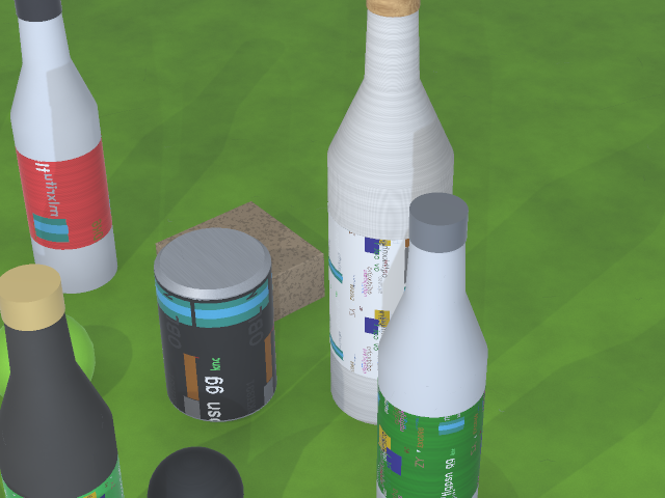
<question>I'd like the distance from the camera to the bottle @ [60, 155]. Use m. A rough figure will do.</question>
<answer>0.96 metres</answer>
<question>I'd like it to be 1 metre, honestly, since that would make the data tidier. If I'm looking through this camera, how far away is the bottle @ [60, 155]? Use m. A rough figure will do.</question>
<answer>0.96 metres</answer>
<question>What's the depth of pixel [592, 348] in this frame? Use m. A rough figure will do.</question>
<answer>0.97 metres</answer>
